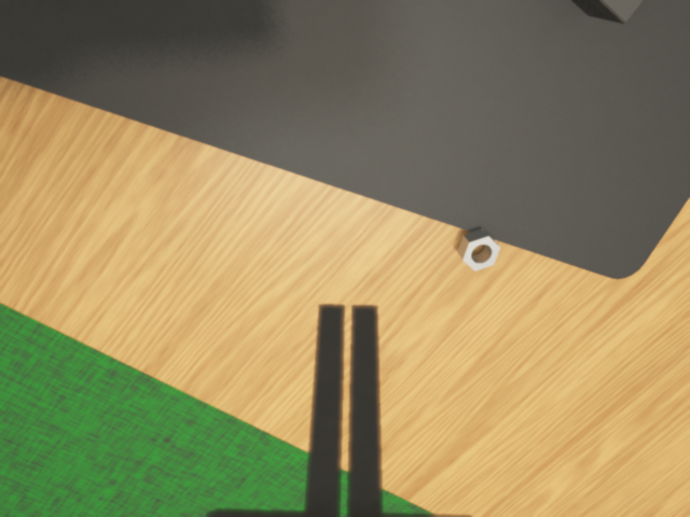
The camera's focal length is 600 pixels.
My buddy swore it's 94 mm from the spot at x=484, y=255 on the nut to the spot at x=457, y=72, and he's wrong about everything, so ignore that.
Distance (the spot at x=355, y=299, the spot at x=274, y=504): 1410 mm.
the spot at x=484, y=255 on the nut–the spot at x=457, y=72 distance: 105 mm.
